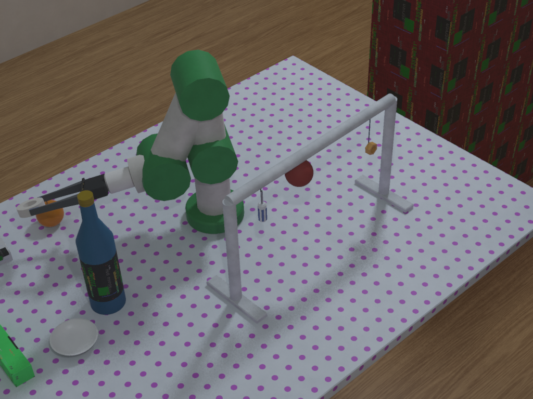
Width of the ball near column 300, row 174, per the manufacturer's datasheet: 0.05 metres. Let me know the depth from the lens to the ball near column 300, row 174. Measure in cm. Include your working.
Physical span: about 5.0 cm (given)
Edge pixels: (289, 183), (312, 168)
Span in pixels = sqrt((312 - 289)^2 + (183 - 168)^2) = 27 px
Focal length: about 860 px
Distance from the camera = focal length * physical span / span in pixels = 860 * 5.0 / 27 = 159.3 cm
